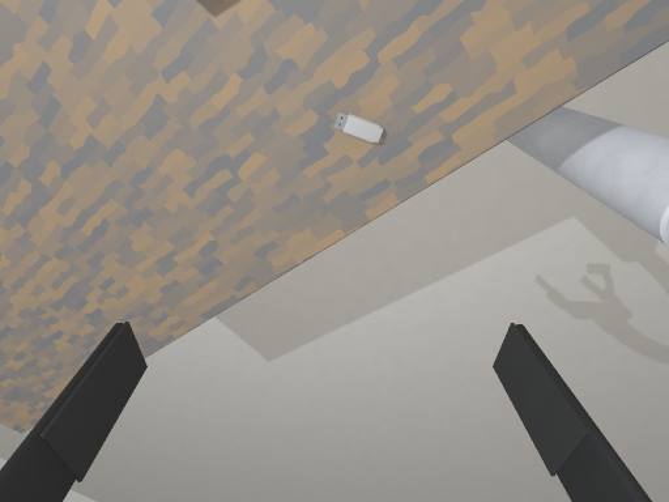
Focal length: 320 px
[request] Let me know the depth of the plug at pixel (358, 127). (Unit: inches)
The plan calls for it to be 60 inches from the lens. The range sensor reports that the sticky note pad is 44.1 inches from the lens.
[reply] Depth: 11.6 inches.
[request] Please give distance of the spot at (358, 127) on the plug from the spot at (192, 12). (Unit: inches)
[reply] My estimate is 6.5 inches.
